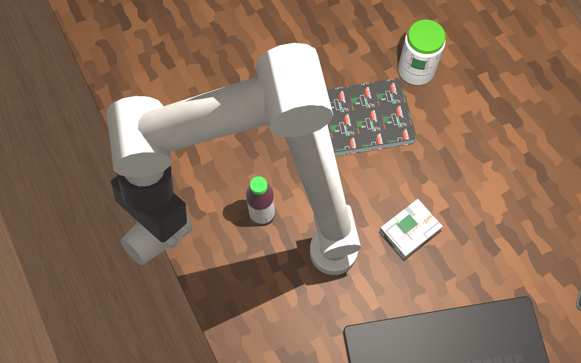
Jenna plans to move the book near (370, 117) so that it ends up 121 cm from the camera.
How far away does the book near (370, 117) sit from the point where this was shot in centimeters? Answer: 145 cm
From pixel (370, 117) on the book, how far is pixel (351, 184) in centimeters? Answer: 15 cm
